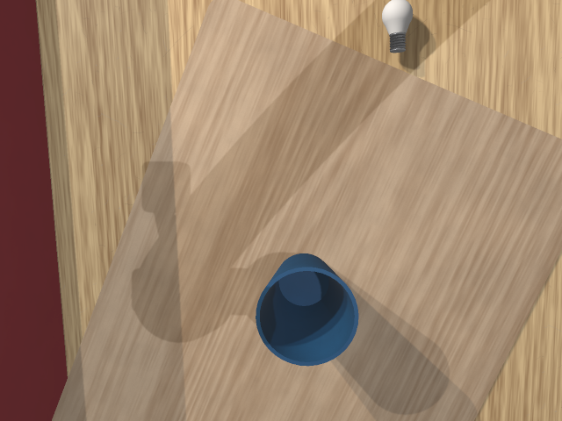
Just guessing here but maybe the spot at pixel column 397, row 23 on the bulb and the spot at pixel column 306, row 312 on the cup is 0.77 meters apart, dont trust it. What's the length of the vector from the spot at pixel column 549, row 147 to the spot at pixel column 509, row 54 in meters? 0.091
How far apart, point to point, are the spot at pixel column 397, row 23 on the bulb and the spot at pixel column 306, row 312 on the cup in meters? 0.263
